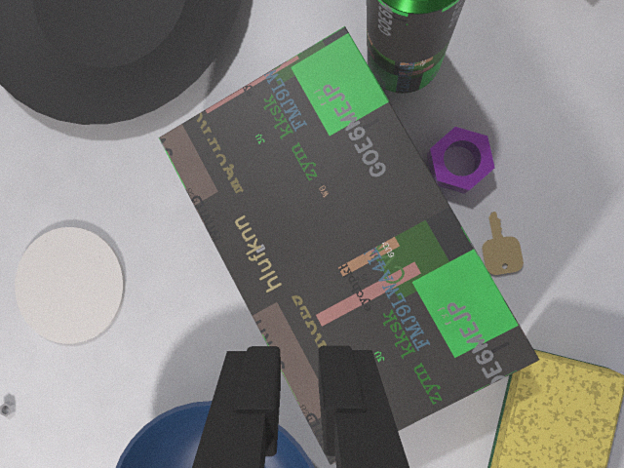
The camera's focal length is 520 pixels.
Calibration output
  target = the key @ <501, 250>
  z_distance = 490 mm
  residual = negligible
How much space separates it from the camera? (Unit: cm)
49

